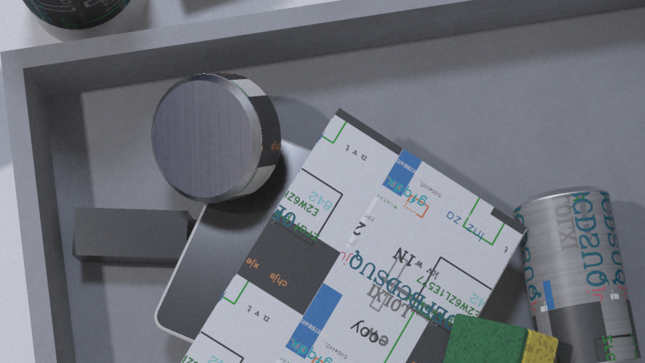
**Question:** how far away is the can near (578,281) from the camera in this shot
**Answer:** ~997 millimeters

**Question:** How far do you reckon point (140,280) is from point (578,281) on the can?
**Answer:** ~302 millimeters

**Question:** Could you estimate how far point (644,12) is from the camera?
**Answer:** ~1102 millimeters

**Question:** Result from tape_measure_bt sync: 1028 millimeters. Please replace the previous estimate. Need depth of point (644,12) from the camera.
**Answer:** 1028 millimeters

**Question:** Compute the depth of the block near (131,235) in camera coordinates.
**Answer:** ~975 millimeters

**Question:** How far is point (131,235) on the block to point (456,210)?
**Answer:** ~207 millimeters

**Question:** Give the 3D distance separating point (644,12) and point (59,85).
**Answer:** ~392 millimeters

